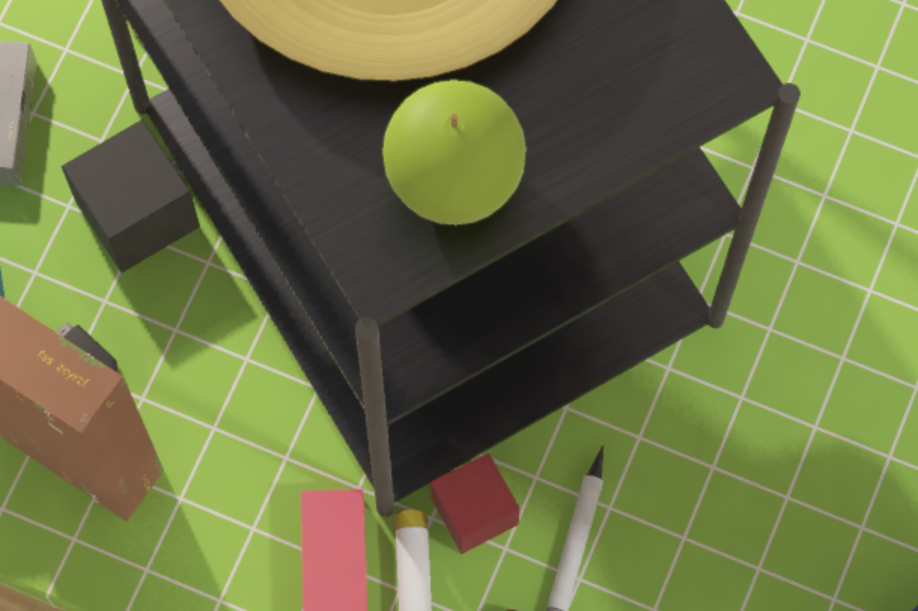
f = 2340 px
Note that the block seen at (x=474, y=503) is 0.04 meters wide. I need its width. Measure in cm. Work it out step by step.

True span = 4.0 cm (given)
There's nothing to calculate: the width is 4.0 cm.
